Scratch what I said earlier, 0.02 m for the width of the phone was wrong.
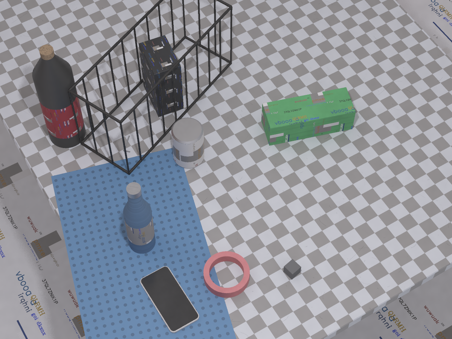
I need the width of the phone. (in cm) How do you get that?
Distance ≈ 195.8 cm
Endpoints: (155, 307), (183, 290)
Size in the image = √((183 − 155)² + (307 − 290)²) = 33 px
Focal length ≈ 910 px
Actual size = distance × size in the image ÷ focal length = 195.8 × 33 ÷ 910 = 7.1 cm
